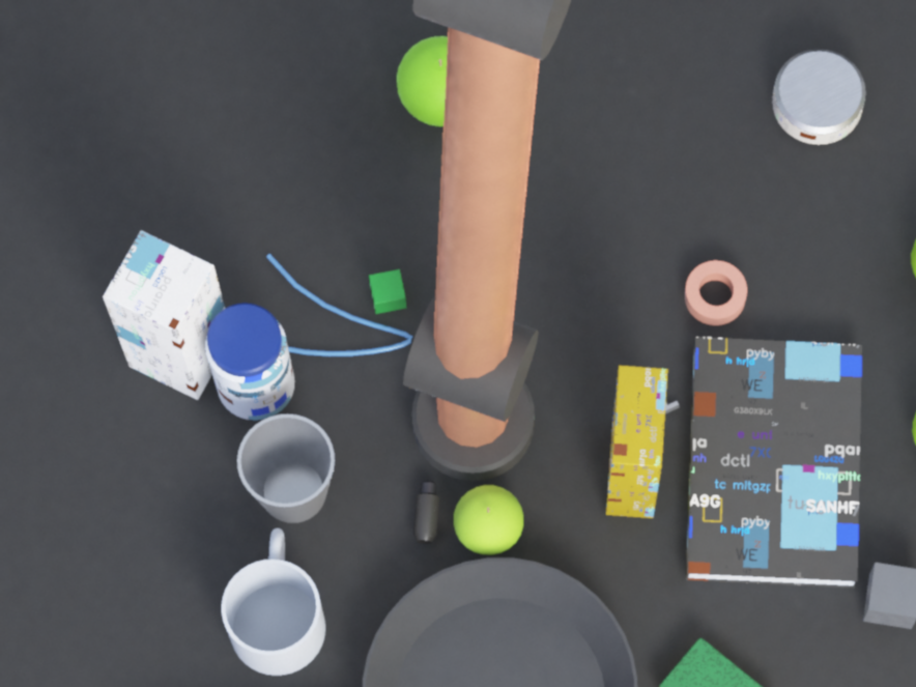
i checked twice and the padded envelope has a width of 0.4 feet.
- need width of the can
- For the can, the width is 0.3 feet.
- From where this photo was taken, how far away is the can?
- Relative to the camera, the can sits at a depth of 9.5 feet.
